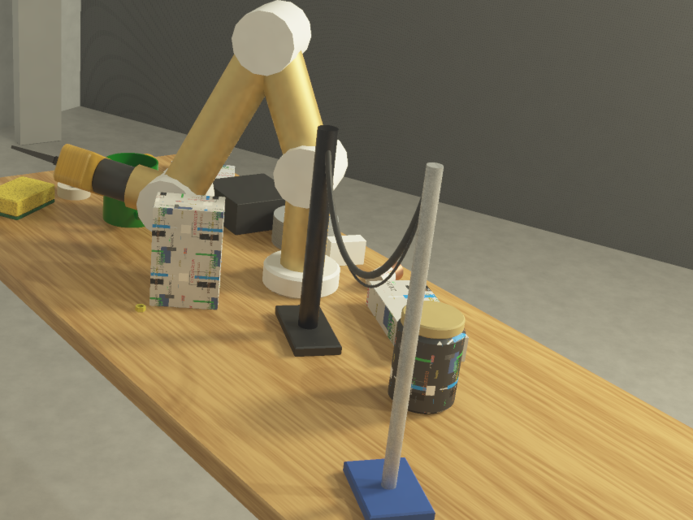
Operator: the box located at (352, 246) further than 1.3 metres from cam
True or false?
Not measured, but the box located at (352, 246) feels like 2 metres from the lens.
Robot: true
